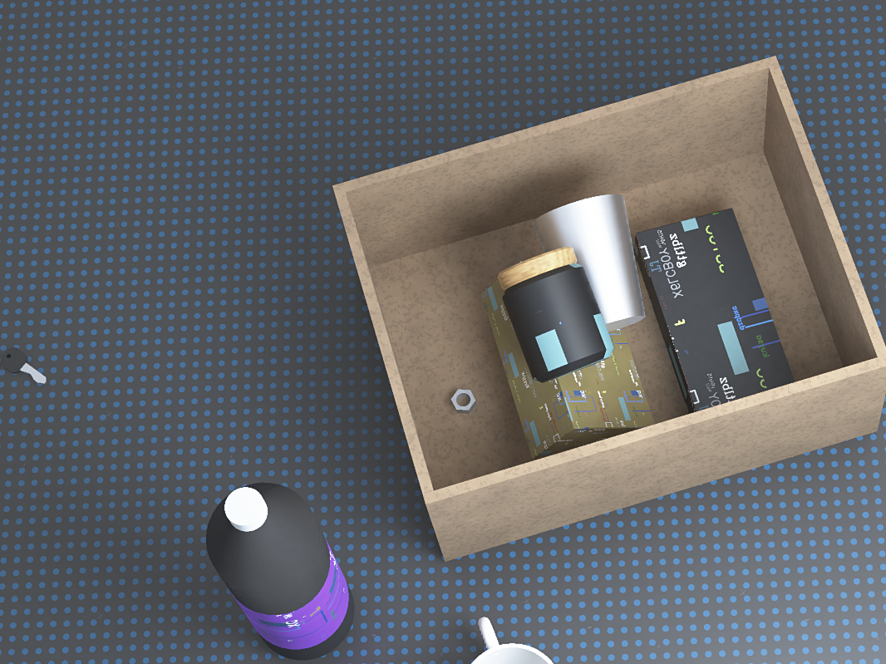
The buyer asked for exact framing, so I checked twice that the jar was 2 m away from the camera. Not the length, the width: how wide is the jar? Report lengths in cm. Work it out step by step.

Distance from the camera ≈ 200.0 cm, as given
Edge pixels: (513, 329), (595, 298)
Span in the image = √((595 - 513)² + (329 - 298)²) = 88 px
Focal length ≈ 2430 px
Actual span = distance from the camera · span in the image / focal length = 200.0 · 88 / 2430 = 7.2 cm
